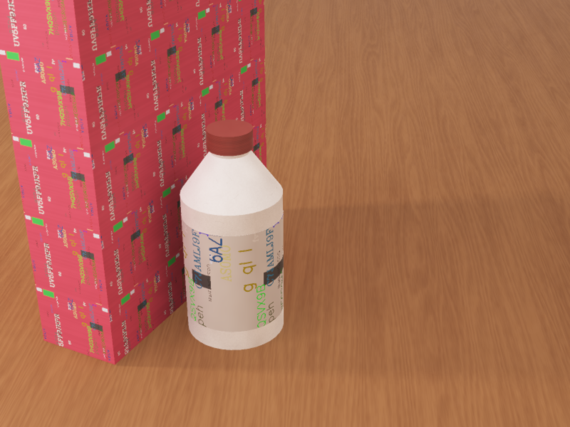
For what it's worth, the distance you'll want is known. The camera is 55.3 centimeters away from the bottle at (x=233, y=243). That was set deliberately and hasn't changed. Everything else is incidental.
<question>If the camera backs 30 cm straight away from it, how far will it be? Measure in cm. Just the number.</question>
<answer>85.3</answer>
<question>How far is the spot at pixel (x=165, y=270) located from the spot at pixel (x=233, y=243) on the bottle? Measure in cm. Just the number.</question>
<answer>7.7</answer>
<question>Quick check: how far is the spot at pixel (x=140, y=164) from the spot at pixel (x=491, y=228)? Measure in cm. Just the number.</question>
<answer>32.5</answer>
